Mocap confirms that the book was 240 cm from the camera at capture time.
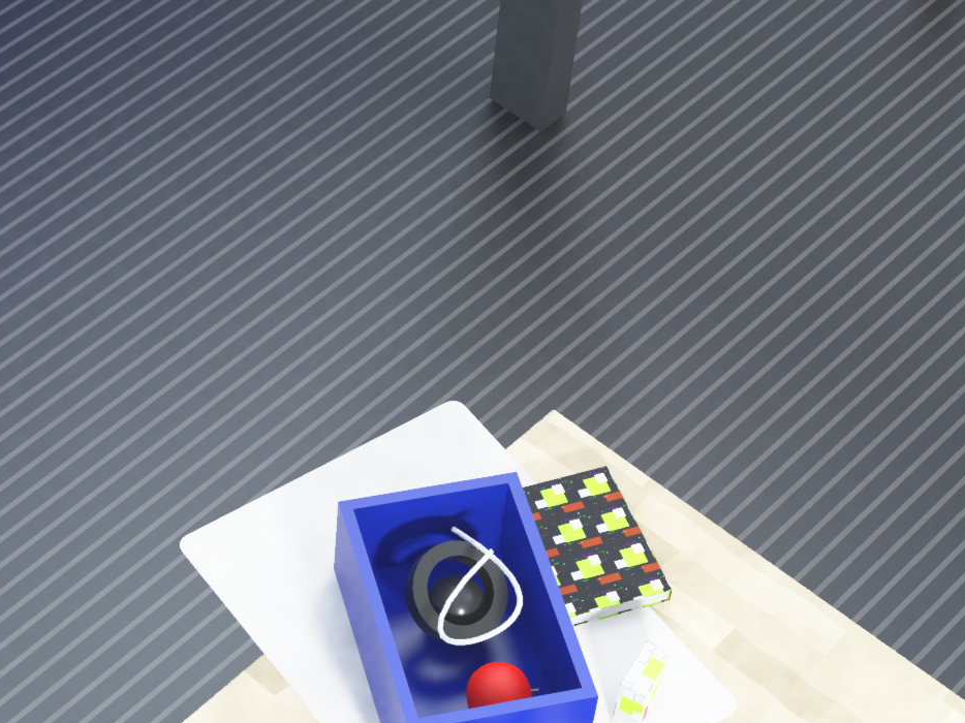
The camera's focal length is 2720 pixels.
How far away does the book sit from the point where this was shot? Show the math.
Depth = 240.0 cm (from the question)
There's nothing to calculate: the depth is 240.0 cm.
